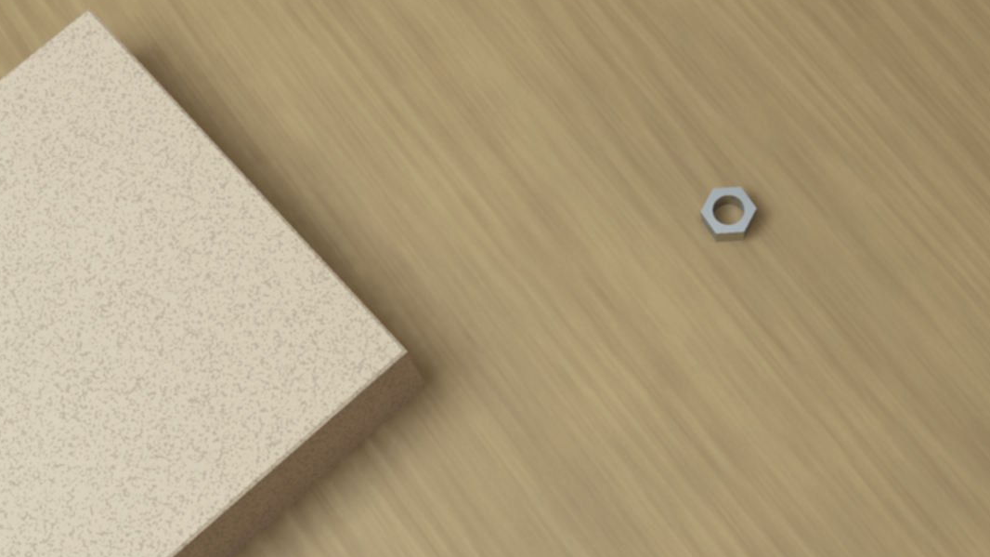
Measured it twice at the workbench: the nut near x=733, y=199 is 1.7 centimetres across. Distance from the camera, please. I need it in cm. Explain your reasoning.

Physical size ~ 1.7 cm (from the question)
Edges: (701, 215), (755, 212)
Size in pixels = sqrt((755 - 701)**2 + (215 - 212)**2) = 54 px
Focal length ~ 1940 px
Distance = focal length * physical size / size in pixels = 1940 * 1.7 / 54 = 61.1 cm
